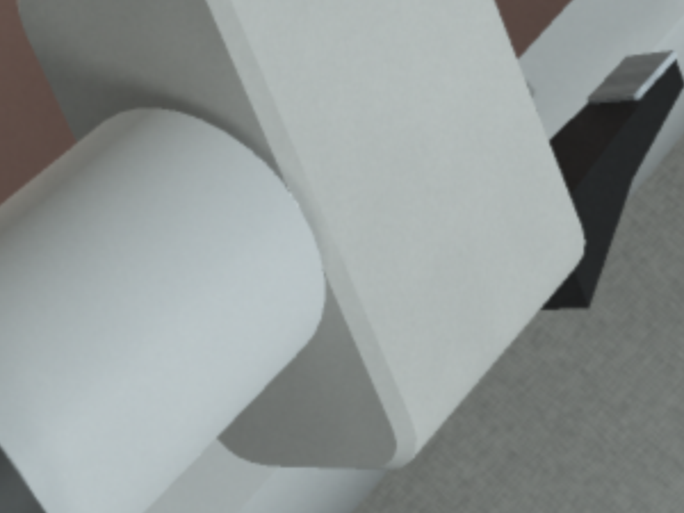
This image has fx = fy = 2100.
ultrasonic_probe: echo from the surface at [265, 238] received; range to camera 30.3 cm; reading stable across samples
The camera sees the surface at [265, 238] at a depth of 30.3 cm.
